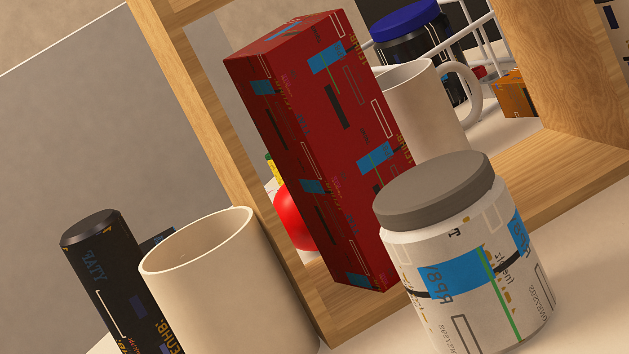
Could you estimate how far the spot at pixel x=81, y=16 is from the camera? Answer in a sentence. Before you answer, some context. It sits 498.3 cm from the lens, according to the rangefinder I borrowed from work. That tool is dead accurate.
The spot at pixel x=81, y=16 sits 498.3 cm from the camera.

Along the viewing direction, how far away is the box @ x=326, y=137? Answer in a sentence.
The box @ x=326, y=137 is at a depth of 100.4 cm.

